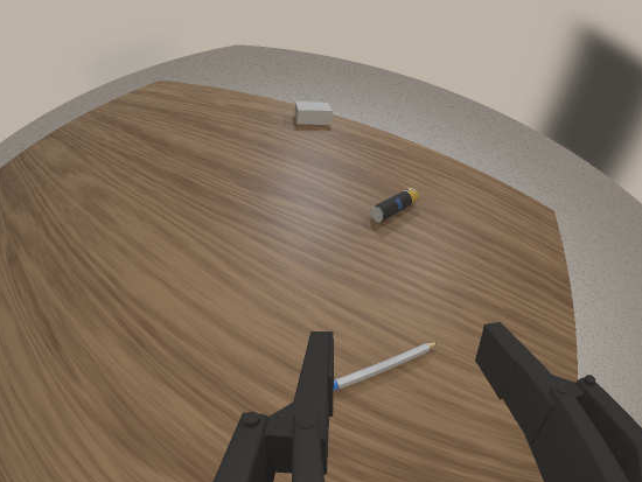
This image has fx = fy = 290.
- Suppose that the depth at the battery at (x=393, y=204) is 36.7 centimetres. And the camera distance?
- 36.7 centimetres
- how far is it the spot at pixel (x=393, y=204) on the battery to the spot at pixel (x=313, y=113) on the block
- 30.2 centimetres
